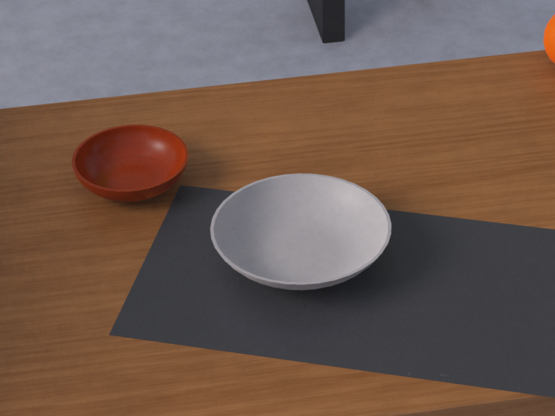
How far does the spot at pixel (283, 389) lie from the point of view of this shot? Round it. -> The camera sees the spot at pixel (283, 389) at a depth of 4ft.
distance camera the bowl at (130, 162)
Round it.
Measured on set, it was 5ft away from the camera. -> The camera sees the bowl at (130, 162) at a depth of 5ft.
